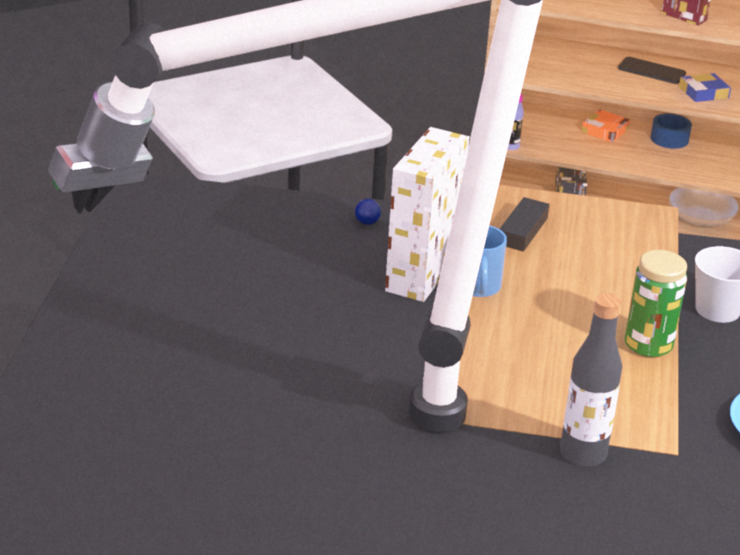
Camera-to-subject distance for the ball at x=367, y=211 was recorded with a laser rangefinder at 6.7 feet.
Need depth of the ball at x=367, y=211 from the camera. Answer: 6.7 feet.
